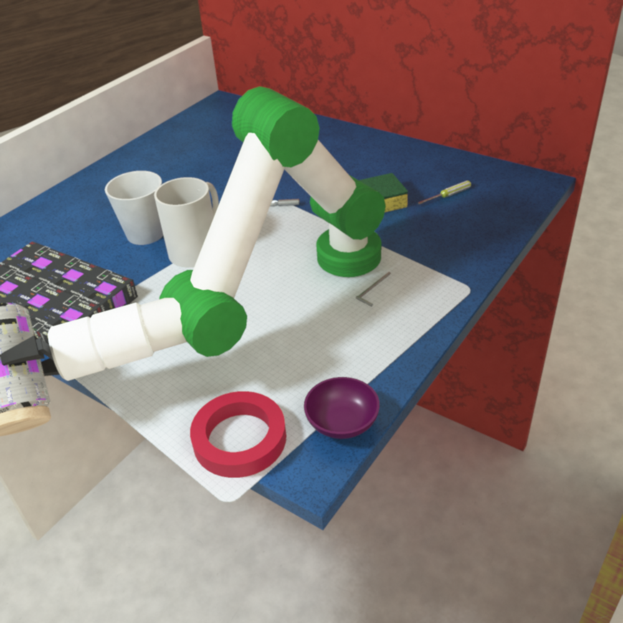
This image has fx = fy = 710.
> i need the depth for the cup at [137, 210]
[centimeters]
about 112.8 cm
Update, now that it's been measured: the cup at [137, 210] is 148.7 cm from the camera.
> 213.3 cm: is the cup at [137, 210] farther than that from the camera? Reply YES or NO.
NO
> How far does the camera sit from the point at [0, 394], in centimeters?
about 103.8 cm
